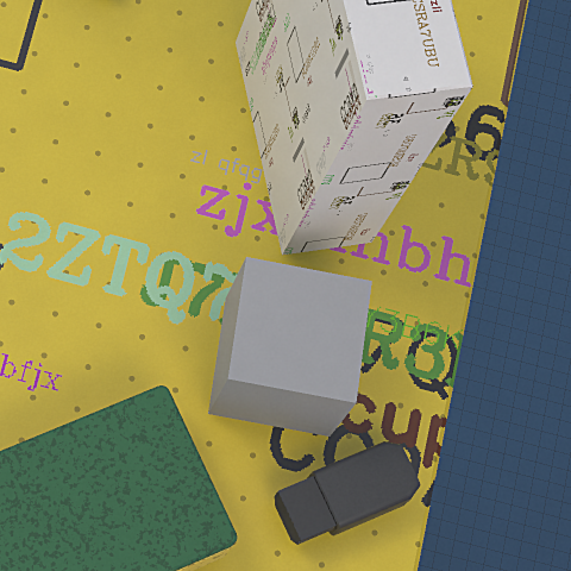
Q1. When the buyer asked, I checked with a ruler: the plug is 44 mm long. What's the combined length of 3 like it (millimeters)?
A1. Going by the figure you gave, it's 132 mm.

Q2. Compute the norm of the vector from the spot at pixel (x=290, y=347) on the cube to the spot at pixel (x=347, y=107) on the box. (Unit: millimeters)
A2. I get 85 mm.

